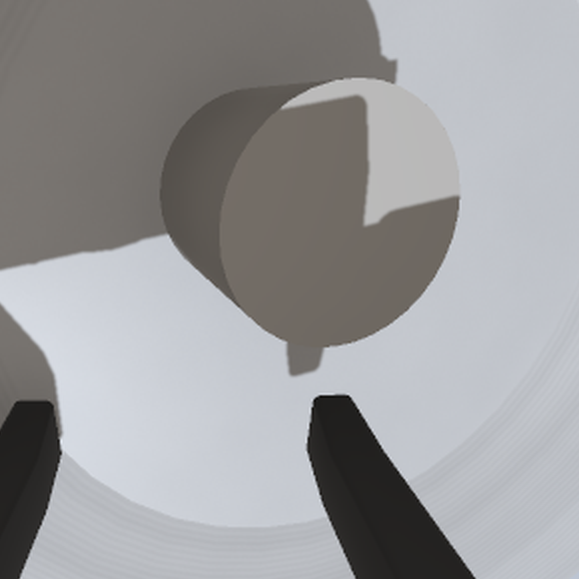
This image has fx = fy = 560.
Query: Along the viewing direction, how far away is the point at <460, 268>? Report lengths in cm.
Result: 15.1 cm
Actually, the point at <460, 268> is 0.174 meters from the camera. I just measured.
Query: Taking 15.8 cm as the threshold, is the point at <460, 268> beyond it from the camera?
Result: yep
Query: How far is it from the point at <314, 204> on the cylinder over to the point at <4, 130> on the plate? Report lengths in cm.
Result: 6.7 cm
